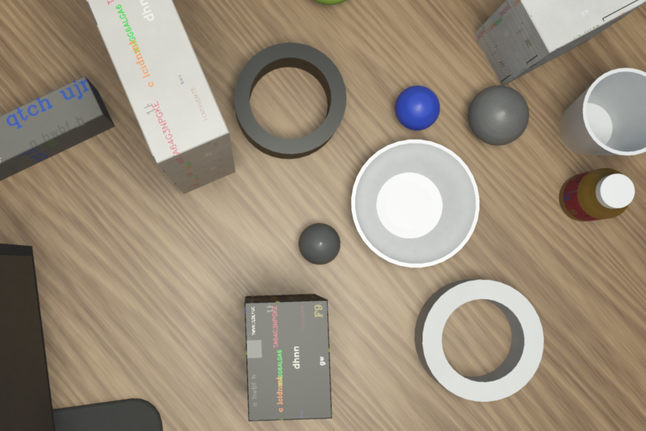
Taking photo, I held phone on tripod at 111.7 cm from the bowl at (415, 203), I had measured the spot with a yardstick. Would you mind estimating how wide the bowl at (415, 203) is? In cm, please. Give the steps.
Distance = 111.7 cm (your figure)
Opposite edges: (351, 203), (478, 203)
Size in the image = 478 - 351 = 127 px
Focal length ≈ 1040 px
Real size = distance · size in the image / focal length = 111.7 · 127 / 1040 = 13.6 cm
